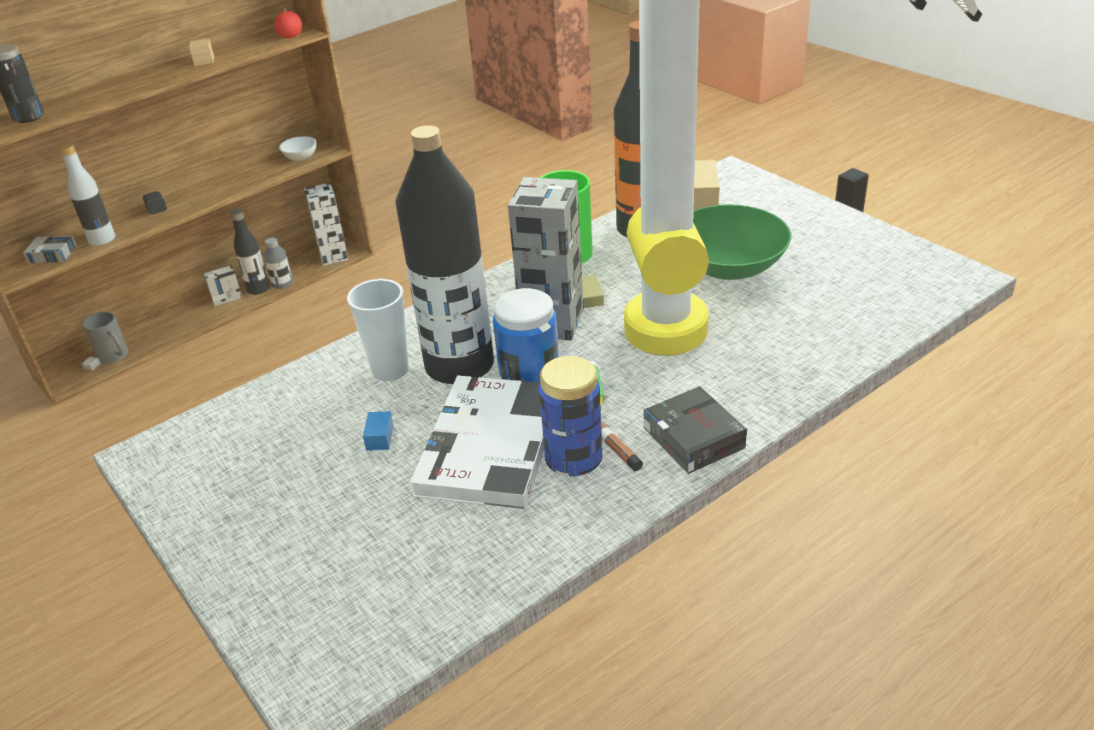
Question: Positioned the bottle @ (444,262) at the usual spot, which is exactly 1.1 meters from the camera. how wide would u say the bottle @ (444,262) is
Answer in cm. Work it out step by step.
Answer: Depth = 110.0 cm (your figure)
Endpoints: (405, 260), (480, 247)
Apparent size = sqrt((480 - 405)^2 + (260 - 247)^2) = 76 px
Focal length: about 1010 px
Actual size = depth * apparent size / focal length = 110.0 * 76 / 1010 = 8.3 cm
